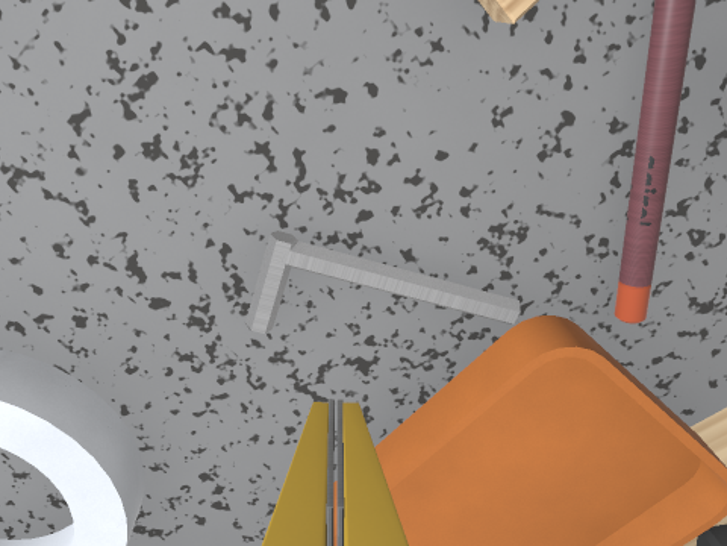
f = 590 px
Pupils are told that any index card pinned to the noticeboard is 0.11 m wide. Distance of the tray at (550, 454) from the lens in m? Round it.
~0.23 m
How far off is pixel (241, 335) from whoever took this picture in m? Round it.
~0.2 m
